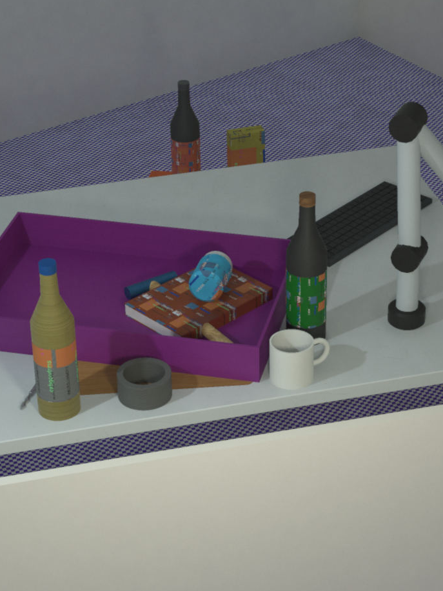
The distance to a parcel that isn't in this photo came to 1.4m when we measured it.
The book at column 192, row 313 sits 3.1m from the camera.
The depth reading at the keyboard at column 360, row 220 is 3.4m.
